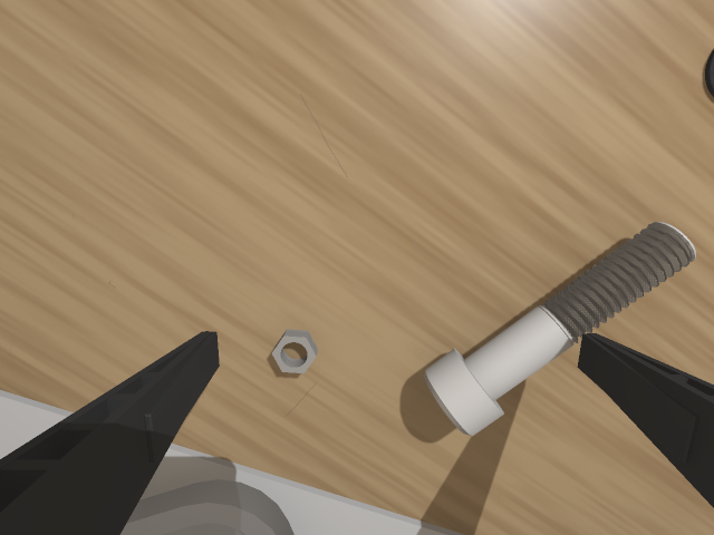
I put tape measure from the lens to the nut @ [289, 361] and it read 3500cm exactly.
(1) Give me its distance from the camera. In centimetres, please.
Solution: That 3500cm doesn't fit this picture. I'd estimate 14.3cm.
